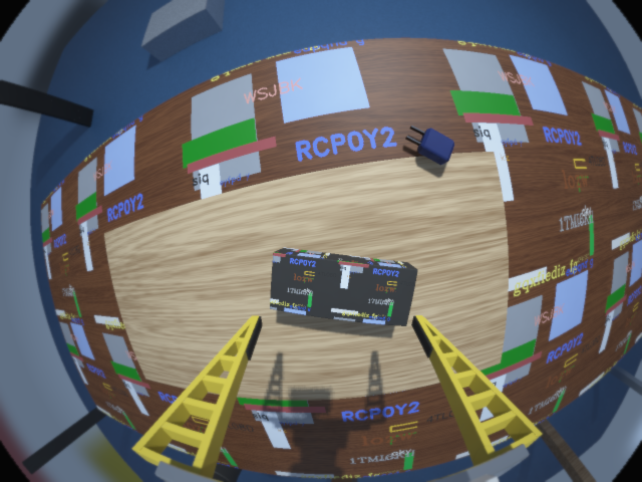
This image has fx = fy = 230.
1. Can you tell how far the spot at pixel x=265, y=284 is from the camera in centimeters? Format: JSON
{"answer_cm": 23.7}
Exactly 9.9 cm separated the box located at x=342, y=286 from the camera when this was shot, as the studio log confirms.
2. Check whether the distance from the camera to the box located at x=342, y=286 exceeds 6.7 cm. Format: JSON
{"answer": true}
